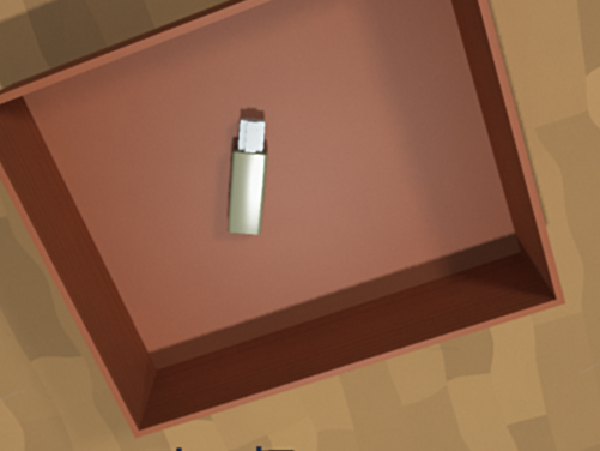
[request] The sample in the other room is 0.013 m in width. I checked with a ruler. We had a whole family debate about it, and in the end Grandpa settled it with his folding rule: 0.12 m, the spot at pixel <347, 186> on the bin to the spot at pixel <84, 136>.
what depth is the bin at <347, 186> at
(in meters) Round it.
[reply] ~0.34 m
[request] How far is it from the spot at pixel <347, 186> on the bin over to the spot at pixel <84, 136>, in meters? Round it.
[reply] 0.12 m
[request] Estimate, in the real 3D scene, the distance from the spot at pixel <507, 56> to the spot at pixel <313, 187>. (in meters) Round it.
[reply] ~0.1 m
